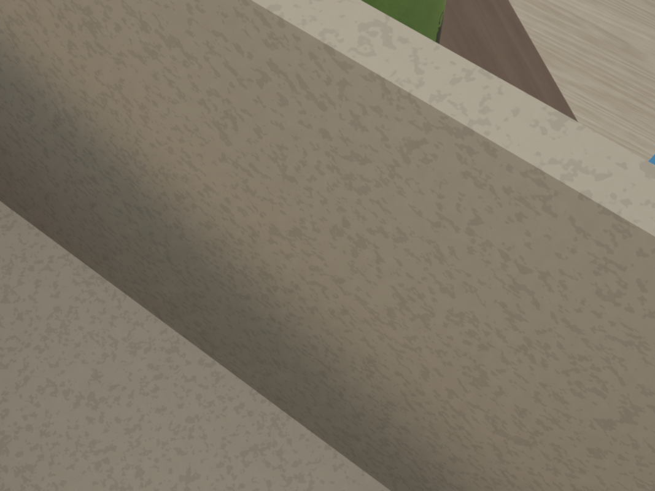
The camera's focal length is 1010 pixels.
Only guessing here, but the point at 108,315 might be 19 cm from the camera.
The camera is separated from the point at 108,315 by 31 cm.
